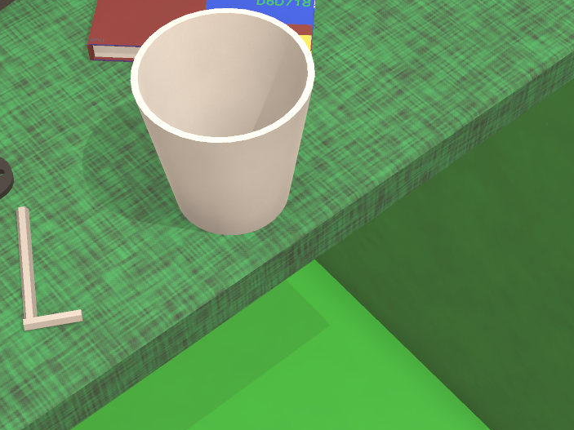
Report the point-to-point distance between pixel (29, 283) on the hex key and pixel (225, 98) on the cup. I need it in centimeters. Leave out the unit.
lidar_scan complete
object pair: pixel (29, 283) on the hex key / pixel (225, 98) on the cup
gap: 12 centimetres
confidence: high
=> 12
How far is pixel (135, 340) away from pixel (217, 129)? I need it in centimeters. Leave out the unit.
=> 11
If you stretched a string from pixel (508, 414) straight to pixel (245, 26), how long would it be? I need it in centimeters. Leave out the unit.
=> 92
